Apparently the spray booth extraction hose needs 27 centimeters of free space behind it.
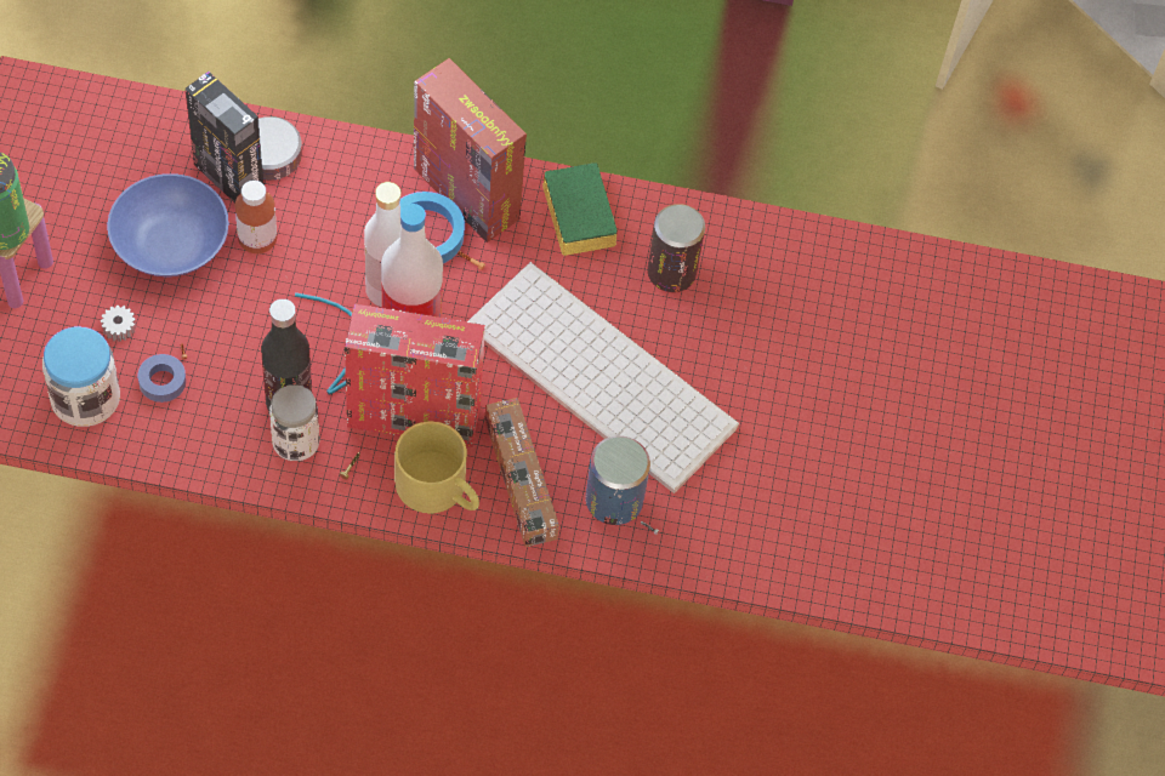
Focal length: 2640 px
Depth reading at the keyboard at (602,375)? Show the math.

Physical span ≈ 35.7 cm
Opposite edges: (497, 293), (707, 459)
Apparent span = √((707 - 497)² + (459 - 293)²) = 268 px
Distance = focal length × physical span / apparent span = 2640 × 35.7 / 268 = 351.7 cm
